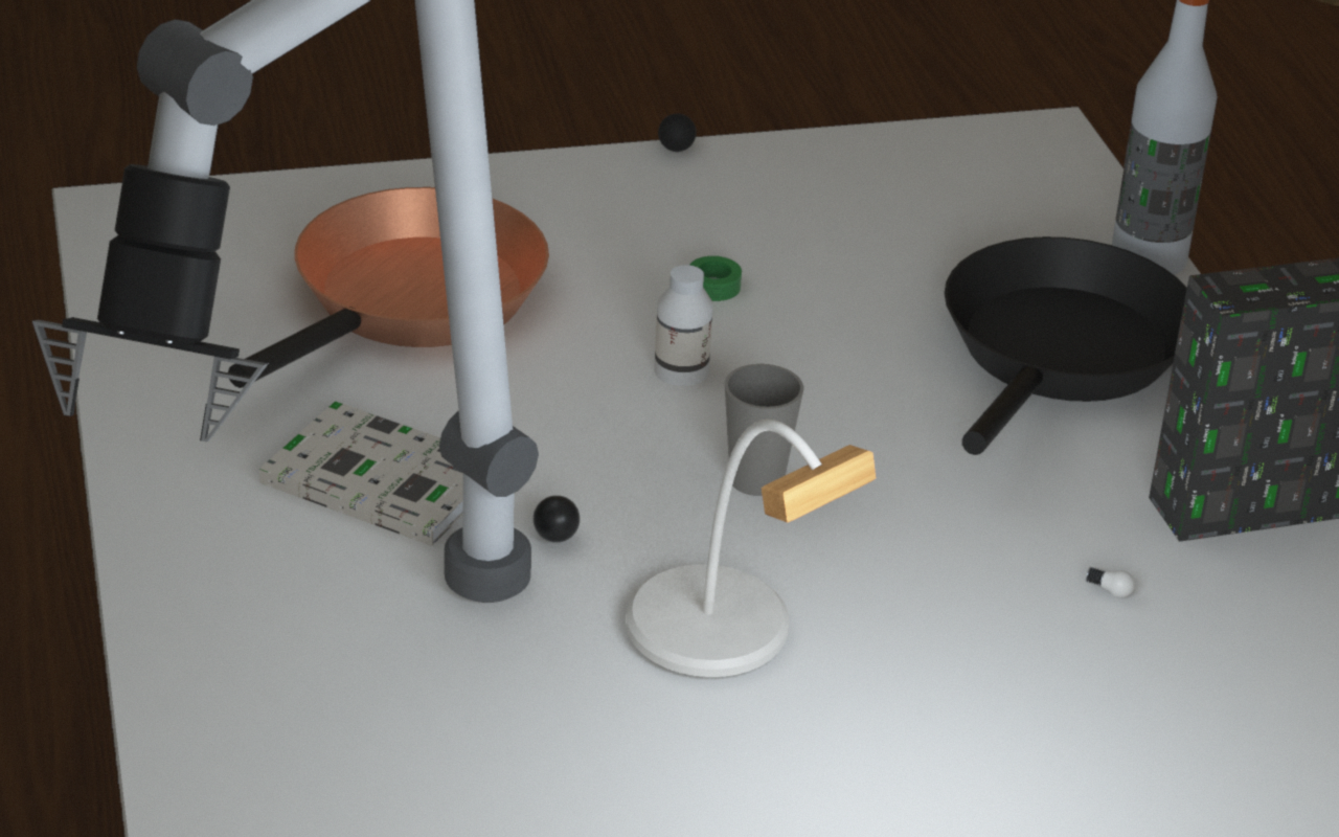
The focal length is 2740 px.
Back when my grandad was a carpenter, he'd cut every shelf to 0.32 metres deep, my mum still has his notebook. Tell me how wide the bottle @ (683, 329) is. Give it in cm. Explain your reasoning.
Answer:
Depth ≈ 247.6 cm
Endpoints: (656, 323), (710, 327)
Apparent size = √((710 − 656)² + (327 − 323)²) = 54 px
True size = depth × apparent size ÷ focal length = 247.6 × 54 ÷ 2740 = 4.9 cm
